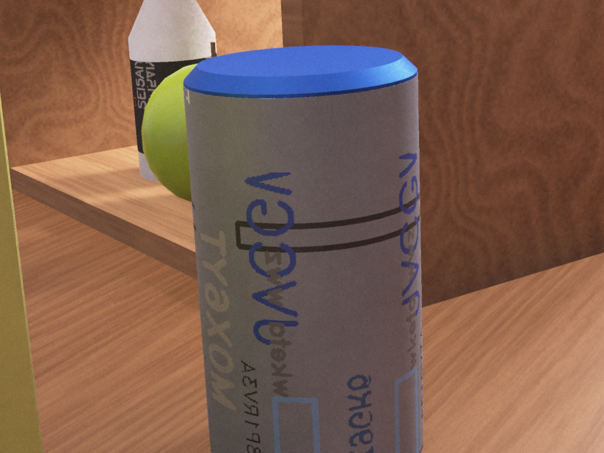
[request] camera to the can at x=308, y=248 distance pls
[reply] 0.302 m.
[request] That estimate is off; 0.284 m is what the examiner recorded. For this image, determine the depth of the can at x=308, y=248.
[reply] 0.284 m.
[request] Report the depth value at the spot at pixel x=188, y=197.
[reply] 0.539 m.
